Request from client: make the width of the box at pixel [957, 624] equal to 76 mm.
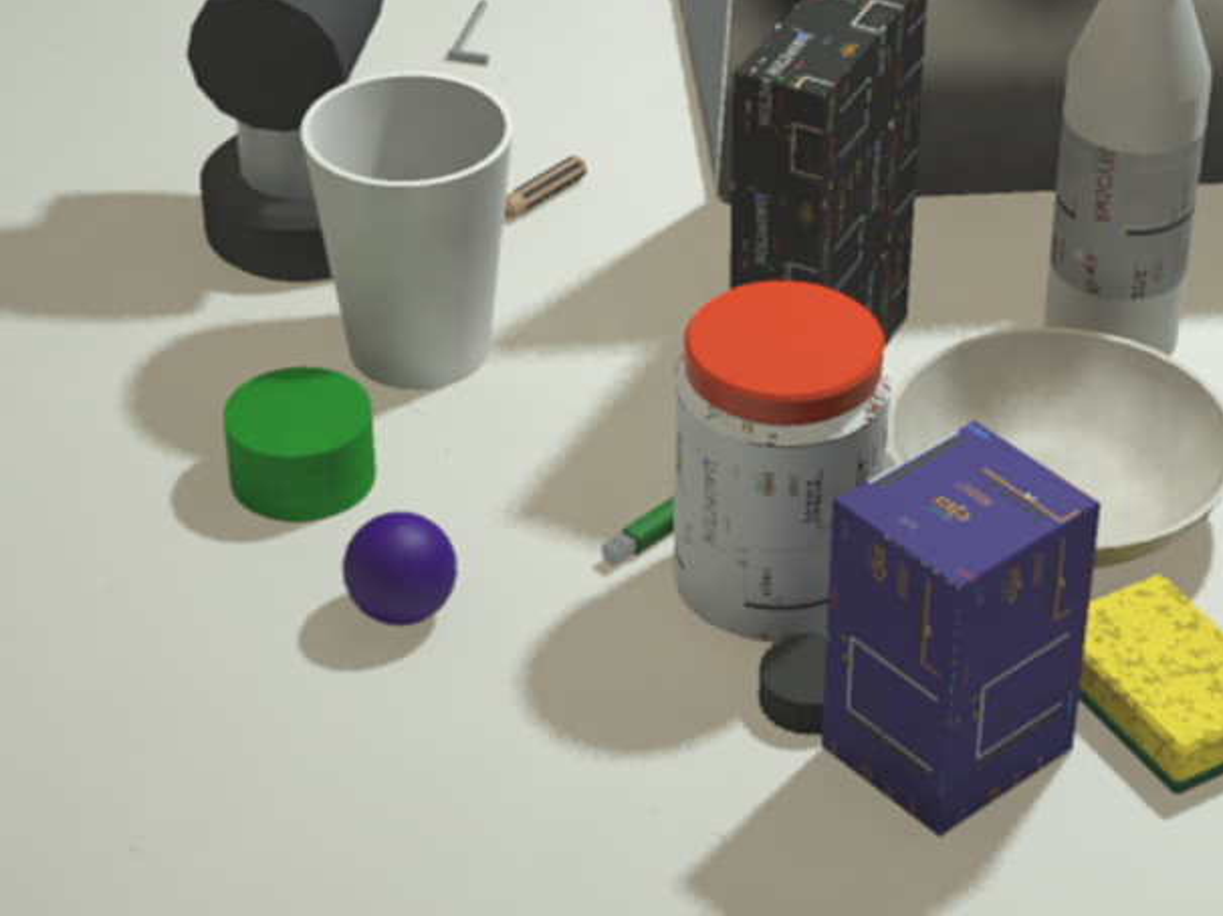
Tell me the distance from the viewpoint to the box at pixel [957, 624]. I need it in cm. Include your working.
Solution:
Real size ≈ 9.5 cm
Edges: (828, 613), (1085, 643)
Apparent size = √((1085 − 828)² + (643 − 613)²) = 259 px
Focal length ≈ 3170 px
Depth = focal length × real size ÷ apparent size = 3170 × 9.5 ÷ 259 = 116.3 cm
